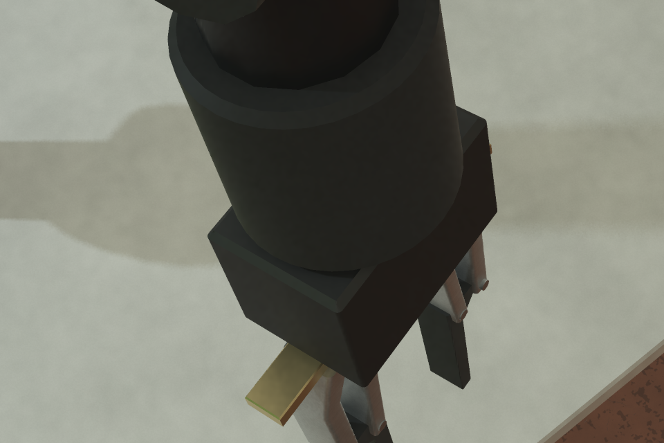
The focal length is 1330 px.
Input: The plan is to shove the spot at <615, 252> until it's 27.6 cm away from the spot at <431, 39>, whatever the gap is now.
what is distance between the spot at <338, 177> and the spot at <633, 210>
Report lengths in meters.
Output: 0.504m
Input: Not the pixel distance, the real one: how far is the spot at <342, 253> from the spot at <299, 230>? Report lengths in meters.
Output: 0.015m
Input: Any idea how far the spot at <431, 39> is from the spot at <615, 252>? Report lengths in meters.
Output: 0.495m
